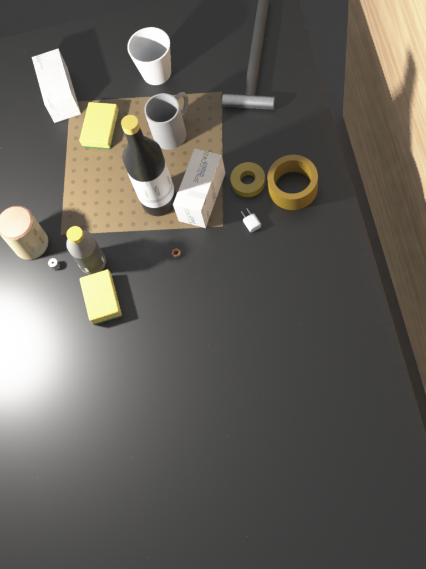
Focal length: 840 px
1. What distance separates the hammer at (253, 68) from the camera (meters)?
approximately 1.81 meters
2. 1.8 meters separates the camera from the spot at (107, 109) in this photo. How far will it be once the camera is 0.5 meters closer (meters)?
1.3 meters
